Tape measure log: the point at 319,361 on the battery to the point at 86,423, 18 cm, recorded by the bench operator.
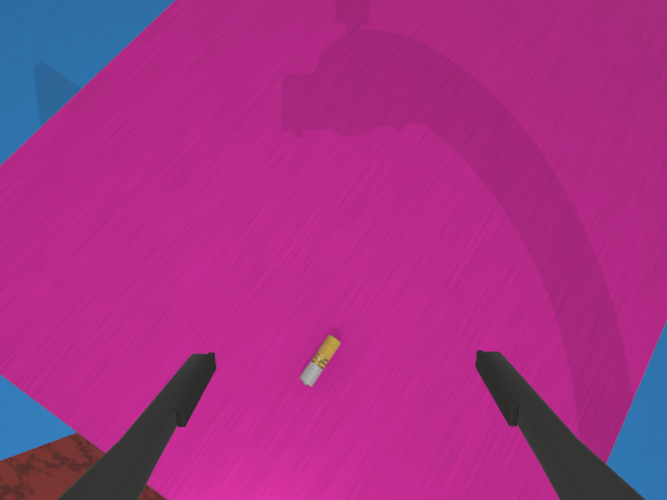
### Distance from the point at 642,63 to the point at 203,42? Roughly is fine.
47 cm

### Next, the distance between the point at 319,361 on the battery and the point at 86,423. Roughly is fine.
18 cm

